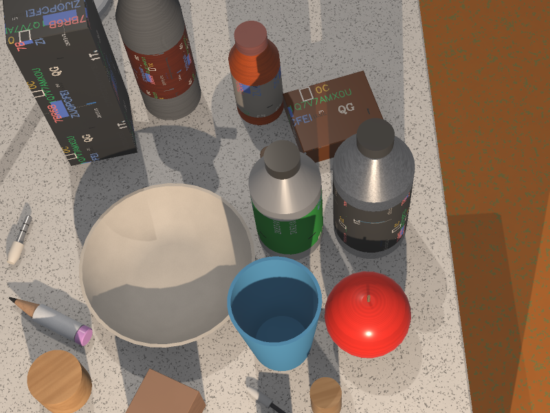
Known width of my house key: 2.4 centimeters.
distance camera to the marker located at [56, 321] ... 86.8 centimeters
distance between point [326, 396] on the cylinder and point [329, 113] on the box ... 28.3 centimeters
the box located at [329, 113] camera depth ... 93.3 centimeters
